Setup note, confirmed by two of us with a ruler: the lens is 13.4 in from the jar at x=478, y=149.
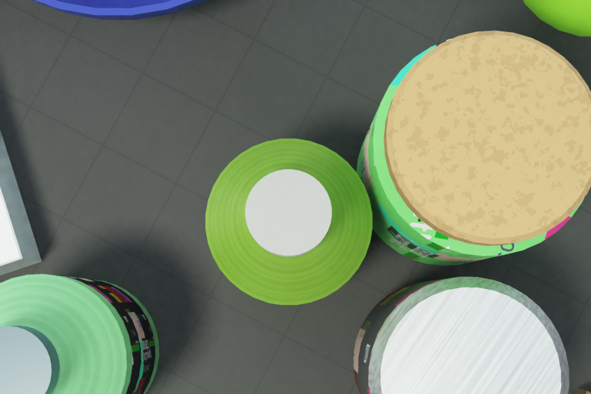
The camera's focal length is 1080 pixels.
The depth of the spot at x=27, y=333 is 12.9 in.
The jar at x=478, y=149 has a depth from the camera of 13.4 in.
